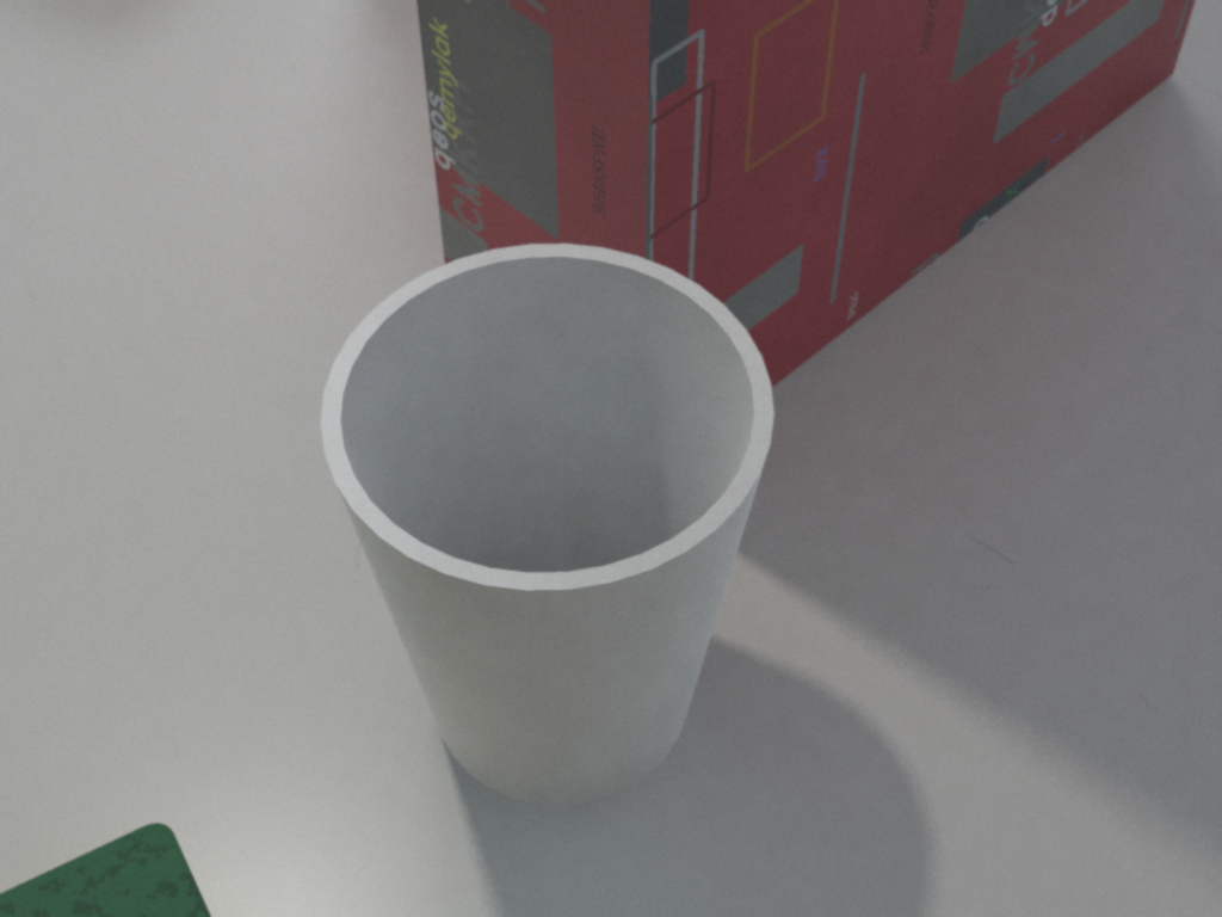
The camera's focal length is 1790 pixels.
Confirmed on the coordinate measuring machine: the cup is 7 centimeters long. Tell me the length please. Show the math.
True size = 7.0 cm, as given
So the length is 7.0 cm.
